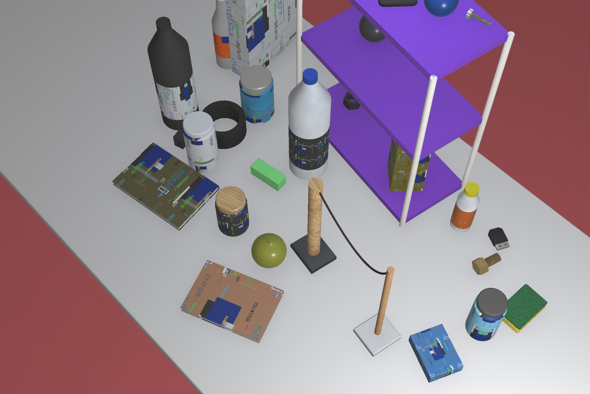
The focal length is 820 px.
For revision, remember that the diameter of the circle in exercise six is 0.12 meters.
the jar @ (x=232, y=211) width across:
0.07 meters
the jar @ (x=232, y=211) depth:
1.69 meters
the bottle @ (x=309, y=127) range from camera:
1.69 meters
